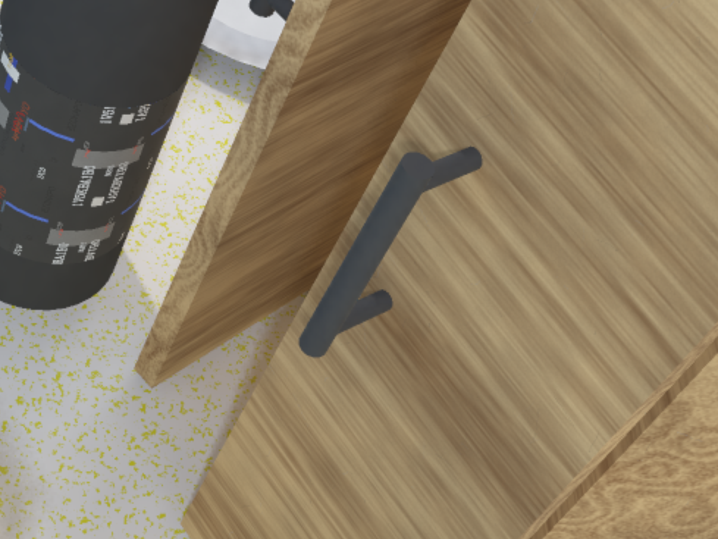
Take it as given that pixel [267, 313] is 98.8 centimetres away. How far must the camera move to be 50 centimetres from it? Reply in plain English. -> Going by the figure you gave, it's 48.8 centimetres.
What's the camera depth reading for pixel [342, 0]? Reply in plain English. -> It's 69.7 centimetres away.
